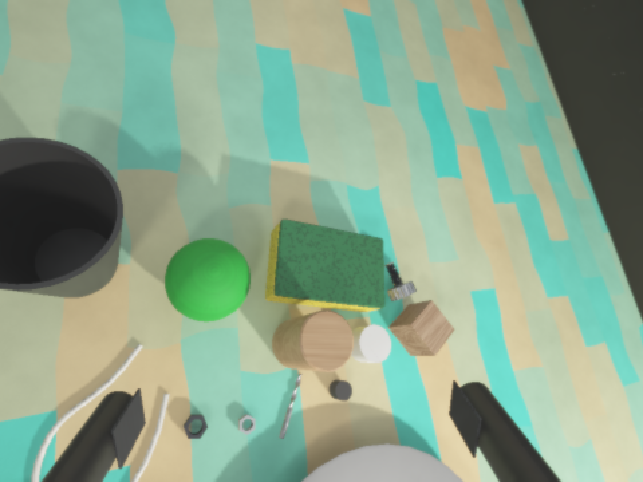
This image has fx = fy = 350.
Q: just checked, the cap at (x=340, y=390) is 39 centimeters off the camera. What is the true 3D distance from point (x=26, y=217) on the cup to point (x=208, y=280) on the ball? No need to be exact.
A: I get 16 centimeters.
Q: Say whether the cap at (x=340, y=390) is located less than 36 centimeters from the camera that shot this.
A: Nope
